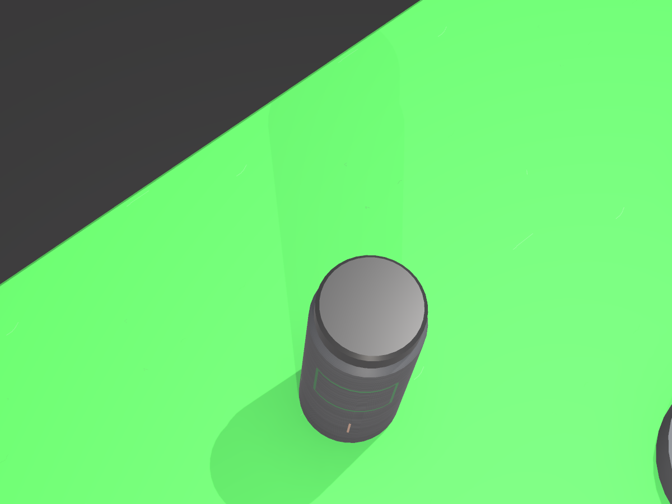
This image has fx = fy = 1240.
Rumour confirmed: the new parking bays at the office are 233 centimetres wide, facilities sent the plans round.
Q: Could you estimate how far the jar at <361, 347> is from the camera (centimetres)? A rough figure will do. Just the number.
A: 59
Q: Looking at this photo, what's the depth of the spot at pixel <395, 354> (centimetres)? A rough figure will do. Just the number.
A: 59
